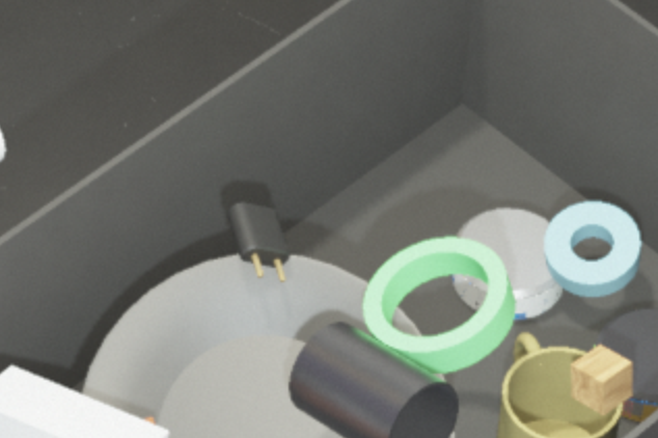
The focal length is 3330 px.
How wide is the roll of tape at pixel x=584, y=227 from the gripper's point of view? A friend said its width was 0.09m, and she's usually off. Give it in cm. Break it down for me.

Depth ≈ 242.9 cm
Opposite edges: (547, 253), (638, 244)
Apparent size = sqrt((638 - 547)^2 + (253 - 244)^2) = 91 px
Real size = depth * apparent size / focal length = 242.9 * 91 / 3330 = 6.6 cm
